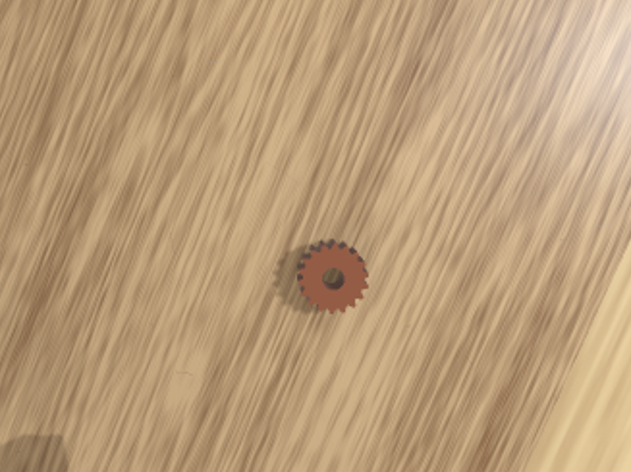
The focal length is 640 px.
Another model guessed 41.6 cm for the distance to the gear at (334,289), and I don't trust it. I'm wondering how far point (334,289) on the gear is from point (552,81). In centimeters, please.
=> around 11.3 cm
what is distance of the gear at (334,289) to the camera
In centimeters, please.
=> around 24.1 cm
